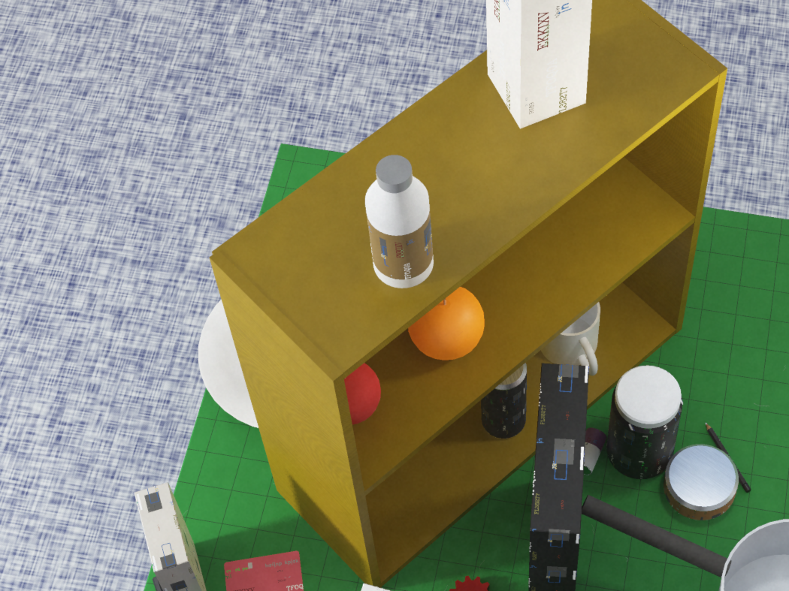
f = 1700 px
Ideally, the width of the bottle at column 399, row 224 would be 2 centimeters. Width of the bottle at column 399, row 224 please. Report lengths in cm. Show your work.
Distance from the camera ~ 145.1 cm
Opposite edges: (368, 224), (430, 218)
Span in the image = sqrt((430 - 368)**2 + (224 - 218)**2) = 62 px
Actual span = distance from the camera * span in the image / focal length = 145.1 * 62 / 1700 = 5.3 cm
